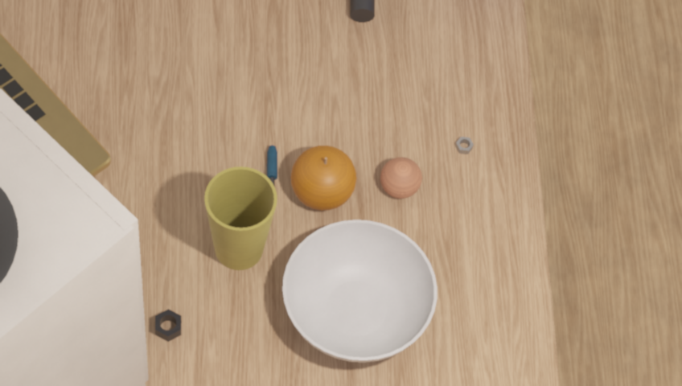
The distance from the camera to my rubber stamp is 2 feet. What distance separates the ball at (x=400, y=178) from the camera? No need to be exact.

6 feet or so.

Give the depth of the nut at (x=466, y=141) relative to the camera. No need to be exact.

Maybe 6 feet.

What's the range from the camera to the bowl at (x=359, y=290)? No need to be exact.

Estimated at 6 feet.

